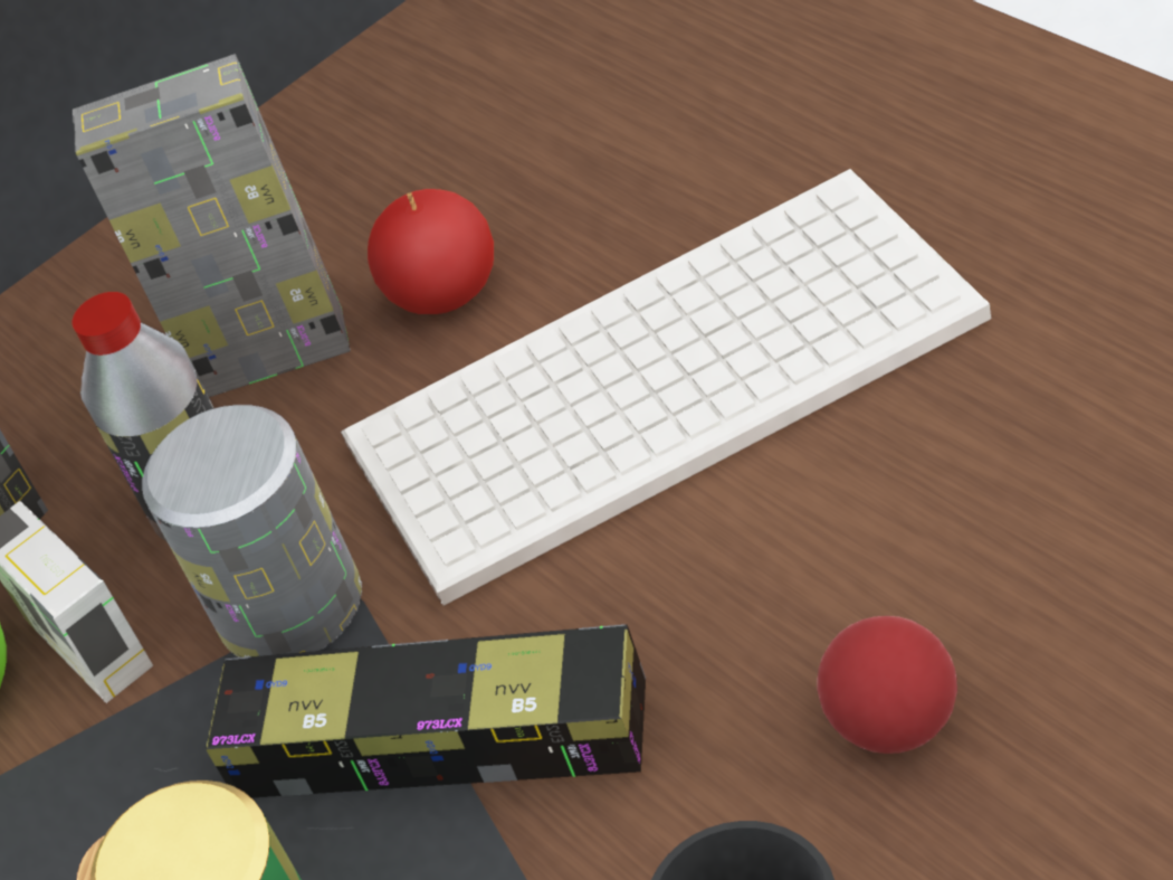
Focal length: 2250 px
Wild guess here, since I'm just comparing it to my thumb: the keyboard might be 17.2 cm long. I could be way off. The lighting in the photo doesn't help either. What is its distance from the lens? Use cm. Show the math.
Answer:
Actual size ~ 30.0 cm
Endpoints: (391, 518), (922, 240)
Size in the image = sqrt((922 - 391)**2 + (518 - 240)**2) = 599 px
Distance from the camera = focal length * actual size / size in the image = 2250 * 30.0 / 599 = 112.7 cm
